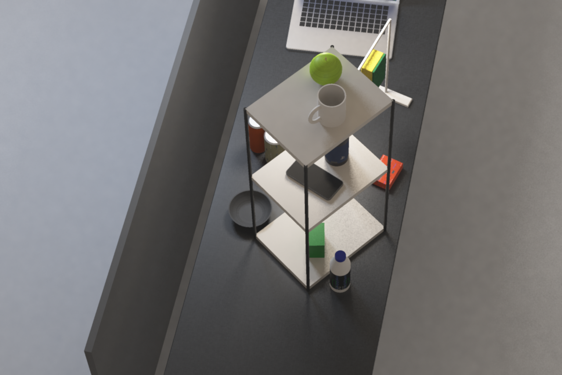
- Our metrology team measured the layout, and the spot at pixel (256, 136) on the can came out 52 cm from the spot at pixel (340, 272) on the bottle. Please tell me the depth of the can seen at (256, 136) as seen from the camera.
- About 436 cm
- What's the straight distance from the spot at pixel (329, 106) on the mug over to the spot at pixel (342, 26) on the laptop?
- About 107 cm
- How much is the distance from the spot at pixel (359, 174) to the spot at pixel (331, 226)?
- About 32 cm
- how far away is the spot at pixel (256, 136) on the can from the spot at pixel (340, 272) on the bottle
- 52 cm
